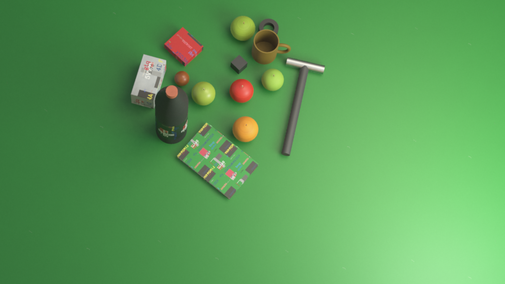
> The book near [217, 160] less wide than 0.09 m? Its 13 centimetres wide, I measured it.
no
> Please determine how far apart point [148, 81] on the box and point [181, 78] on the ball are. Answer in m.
0.1
